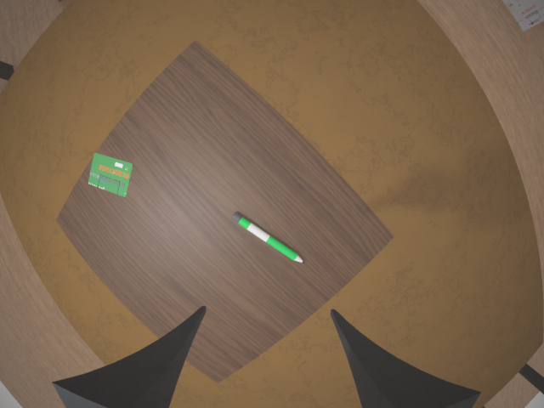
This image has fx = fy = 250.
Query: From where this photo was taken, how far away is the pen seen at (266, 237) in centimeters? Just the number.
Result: 34.4
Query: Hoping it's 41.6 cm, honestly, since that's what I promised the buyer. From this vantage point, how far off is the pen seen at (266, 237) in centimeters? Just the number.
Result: 34.4
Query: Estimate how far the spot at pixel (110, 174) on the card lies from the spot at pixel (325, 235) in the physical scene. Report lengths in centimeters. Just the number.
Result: 34.7
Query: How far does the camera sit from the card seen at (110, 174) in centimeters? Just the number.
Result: 34.6
